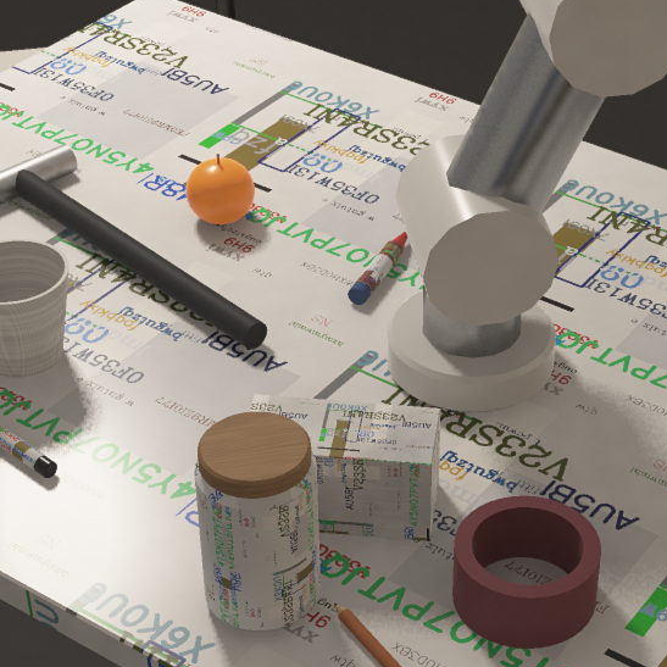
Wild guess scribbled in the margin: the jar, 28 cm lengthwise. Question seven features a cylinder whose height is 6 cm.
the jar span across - 7.7 cm
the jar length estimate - 14.8 cm
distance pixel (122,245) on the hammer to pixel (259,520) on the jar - 46.4 cm
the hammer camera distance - 151.3 cm
